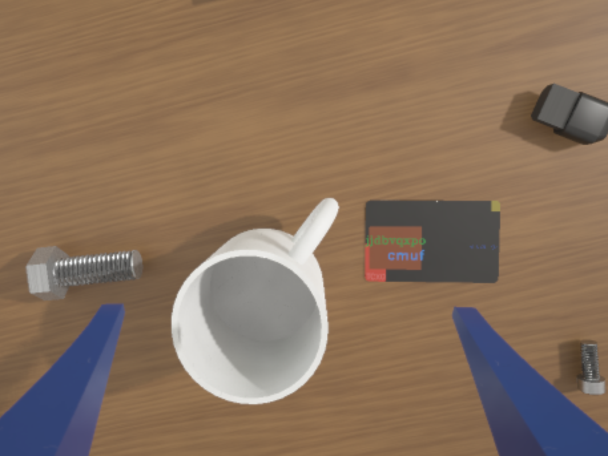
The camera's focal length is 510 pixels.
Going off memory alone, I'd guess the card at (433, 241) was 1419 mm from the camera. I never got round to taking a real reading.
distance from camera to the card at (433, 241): 344 mm
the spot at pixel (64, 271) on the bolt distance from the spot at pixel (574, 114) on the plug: 331 mm
